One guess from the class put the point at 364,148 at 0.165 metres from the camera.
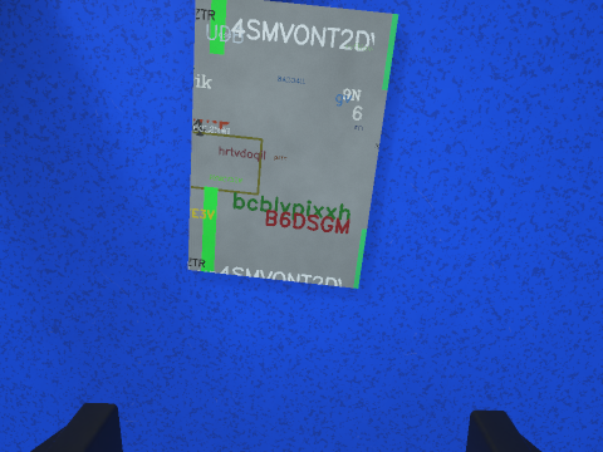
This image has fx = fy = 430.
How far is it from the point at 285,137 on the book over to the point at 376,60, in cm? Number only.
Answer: 7.9
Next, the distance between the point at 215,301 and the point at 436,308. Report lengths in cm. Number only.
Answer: 17.9
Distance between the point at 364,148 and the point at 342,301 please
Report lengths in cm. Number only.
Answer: 12.5
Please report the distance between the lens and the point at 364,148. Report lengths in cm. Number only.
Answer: 29.8
